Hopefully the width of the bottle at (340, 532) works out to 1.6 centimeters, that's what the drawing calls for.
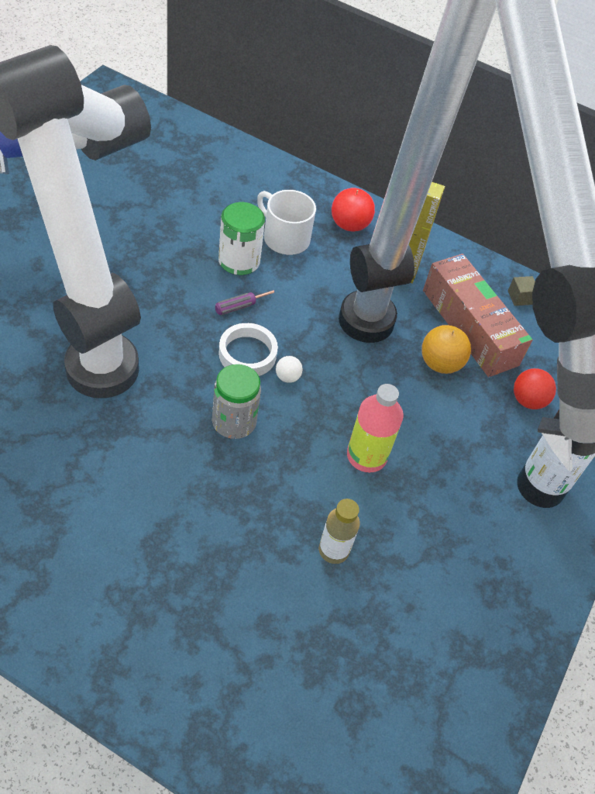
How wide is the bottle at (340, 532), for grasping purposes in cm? 4.4
